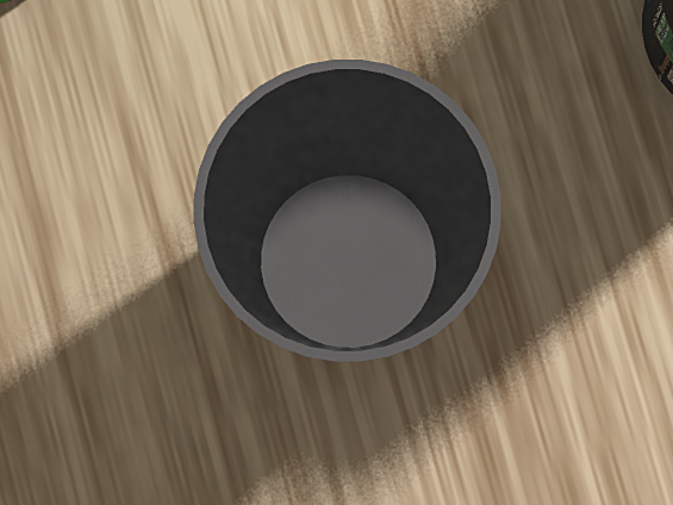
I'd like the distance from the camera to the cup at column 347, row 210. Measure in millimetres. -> 868 mm
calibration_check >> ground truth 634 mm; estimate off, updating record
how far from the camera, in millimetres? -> 634 mm
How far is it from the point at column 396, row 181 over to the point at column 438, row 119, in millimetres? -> 53 mm
